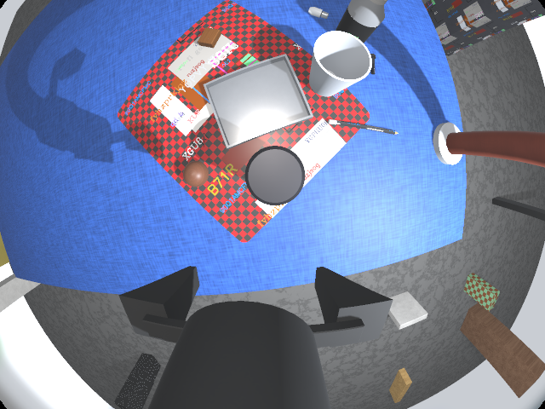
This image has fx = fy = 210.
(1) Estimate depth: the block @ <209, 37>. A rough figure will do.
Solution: ~27 centimetres
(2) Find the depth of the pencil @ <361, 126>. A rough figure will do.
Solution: ~32 centimetres
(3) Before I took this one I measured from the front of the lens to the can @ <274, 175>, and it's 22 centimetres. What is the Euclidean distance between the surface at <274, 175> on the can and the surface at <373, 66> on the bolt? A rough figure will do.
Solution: ~29 centimetres
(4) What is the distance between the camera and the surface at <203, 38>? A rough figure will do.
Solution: ~27 centimetres
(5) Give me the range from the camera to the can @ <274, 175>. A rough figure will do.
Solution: 22 centimetres
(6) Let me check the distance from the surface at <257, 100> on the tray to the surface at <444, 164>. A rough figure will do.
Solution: ~40 centimetres
